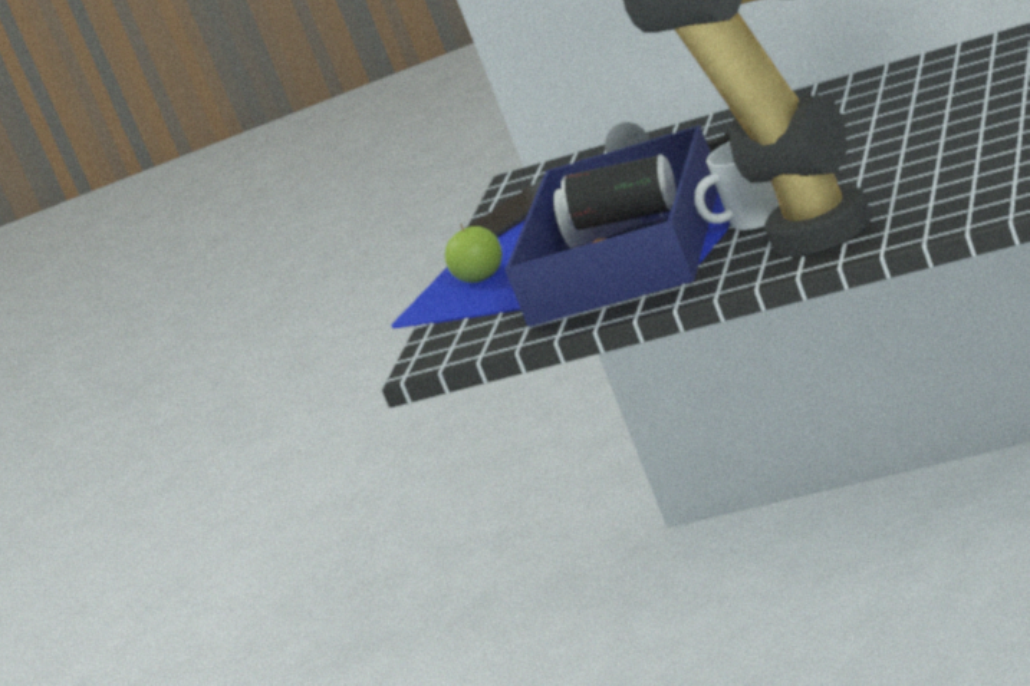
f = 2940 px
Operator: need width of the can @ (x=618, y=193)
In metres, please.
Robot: 0.06
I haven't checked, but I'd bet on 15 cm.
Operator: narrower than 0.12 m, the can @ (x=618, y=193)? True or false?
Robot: true
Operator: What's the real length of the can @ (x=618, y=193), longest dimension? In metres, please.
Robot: 0.13
